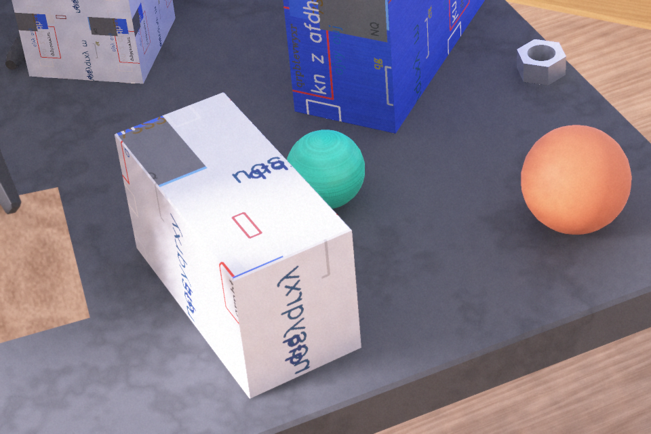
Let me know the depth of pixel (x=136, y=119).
I'd say 37.8 in.

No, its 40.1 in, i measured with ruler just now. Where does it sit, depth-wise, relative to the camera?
The camera is 40.1 in from pixel (x=136, y=119).

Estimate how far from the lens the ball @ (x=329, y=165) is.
It's 35.7 in away.

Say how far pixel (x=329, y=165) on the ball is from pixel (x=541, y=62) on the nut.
Straight line: 7.1 in.

